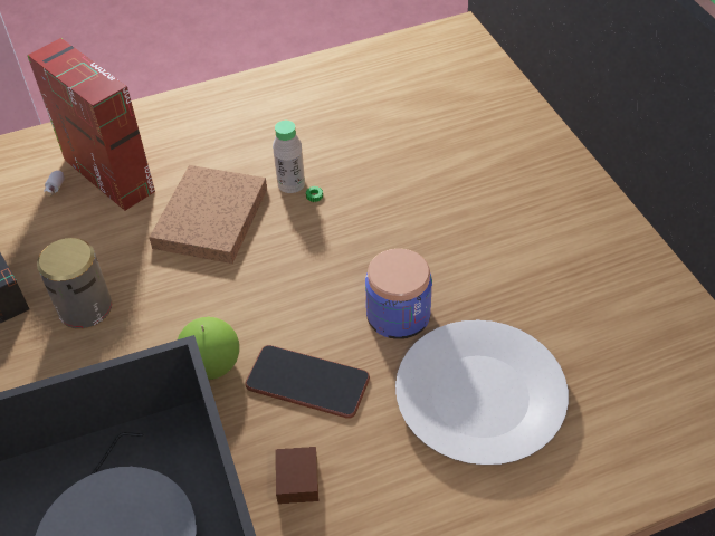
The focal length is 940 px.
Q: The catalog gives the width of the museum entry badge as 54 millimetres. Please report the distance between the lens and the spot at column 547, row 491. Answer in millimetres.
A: 1101
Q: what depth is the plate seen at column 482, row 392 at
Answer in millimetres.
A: 1189
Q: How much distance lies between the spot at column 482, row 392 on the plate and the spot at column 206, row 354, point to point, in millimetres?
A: 350
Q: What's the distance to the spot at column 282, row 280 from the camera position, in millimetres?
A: 1324
